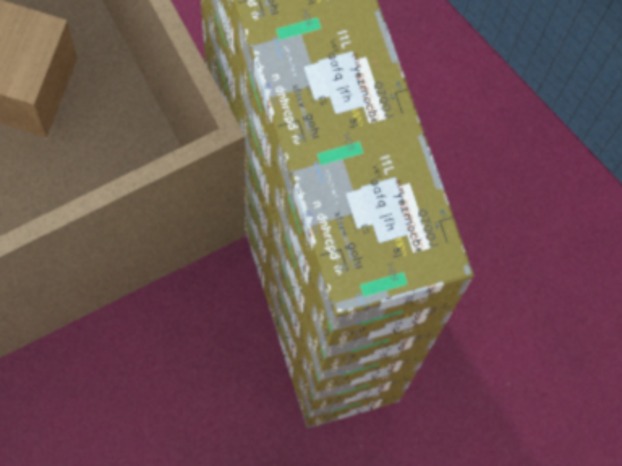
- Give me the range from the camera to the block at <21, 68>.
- 82.3 cm
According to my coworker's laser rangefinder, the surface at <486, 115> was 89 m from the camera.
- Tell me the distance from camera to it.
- I think there's been a mix-up: it looks like 88.8 cm, not 89 m.
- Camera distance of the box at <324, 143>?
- 57.7 cm
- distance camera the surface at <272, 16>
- 59 cm
